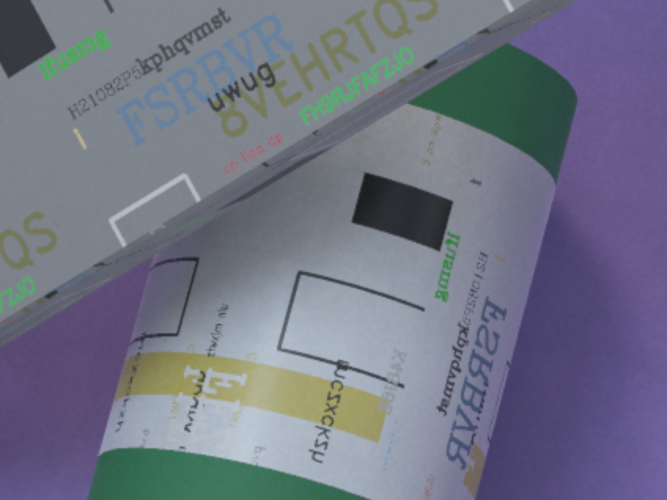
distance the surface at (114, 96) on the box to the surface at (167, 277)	0.05m
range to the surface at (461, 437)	0.92m
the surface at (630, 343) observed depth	0.96m
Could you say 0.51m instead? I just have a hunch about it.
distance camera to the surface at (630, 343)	0.96m
